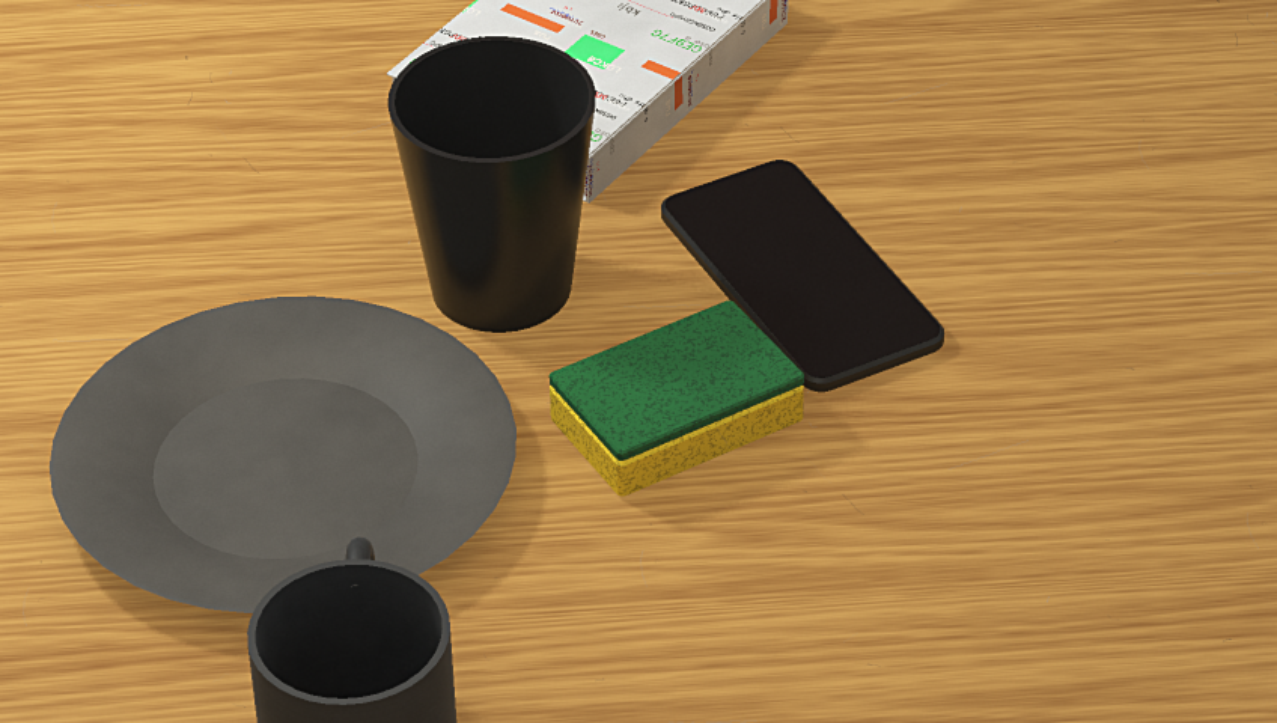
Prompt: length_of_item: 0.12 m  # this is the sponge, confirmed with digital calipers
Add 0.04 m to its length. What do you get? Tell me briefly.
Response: That comes to 0.16 m.

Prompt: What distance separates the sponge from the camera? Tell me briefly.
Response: 1.89 m from the camera.

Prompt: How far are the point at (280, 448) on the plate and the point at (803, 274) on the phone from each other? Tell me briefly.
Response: Straight line: 0.31 m.

